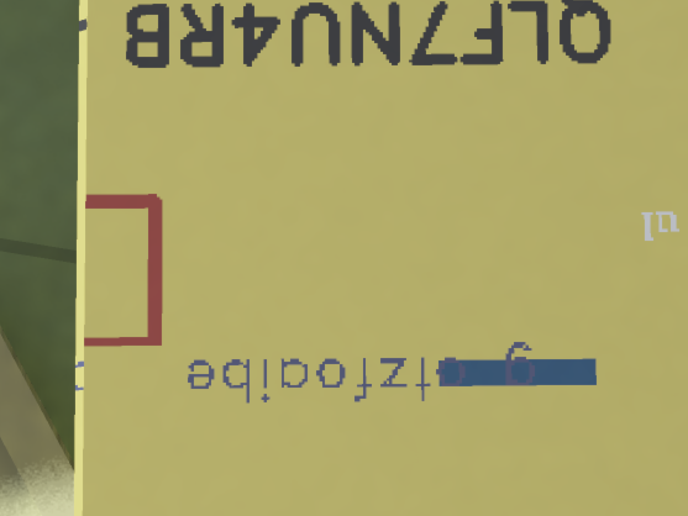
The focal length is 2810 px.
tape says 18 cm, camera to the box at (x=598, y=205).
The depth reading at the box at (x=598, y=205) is 18 cm.
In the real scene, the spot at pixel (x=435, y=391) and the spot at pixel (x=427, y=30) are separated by 2.4 cm, point to point.
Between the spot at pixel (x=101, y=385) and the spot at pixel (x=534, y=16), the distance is 3.7 cm.
